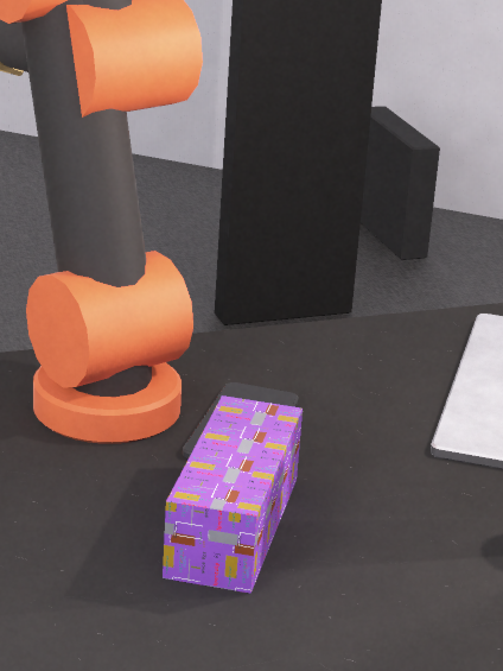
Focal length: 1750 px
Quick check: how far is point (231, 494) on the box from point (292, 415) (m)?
0.15

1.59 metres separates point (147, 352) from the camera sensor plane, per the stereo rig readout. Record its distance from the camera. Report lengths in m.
1.59

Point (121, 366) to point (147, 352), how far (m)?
0.03

